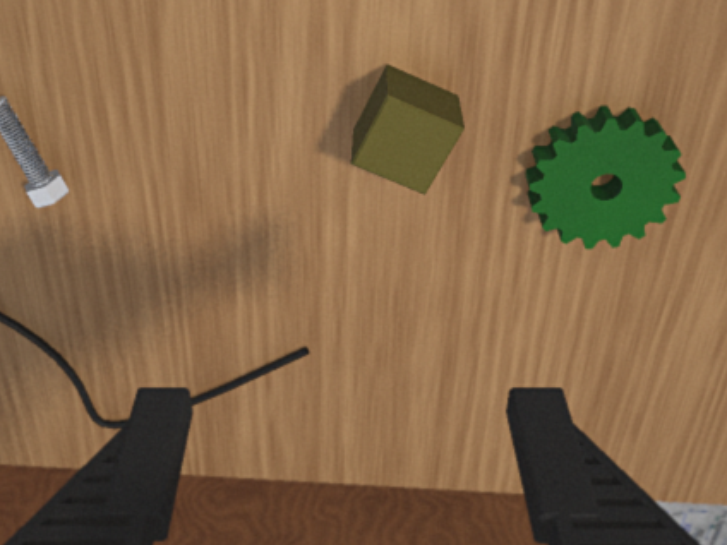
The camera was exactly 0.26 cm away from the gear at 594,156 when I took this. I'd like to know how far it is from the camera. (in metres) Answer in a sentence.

I think there's been a mix-up: it looks like 0.264 metres, not 0.26 cm.

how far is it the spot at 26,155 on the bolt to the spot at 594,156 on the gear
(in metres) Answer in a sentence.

The distance is about 0.187 metres.

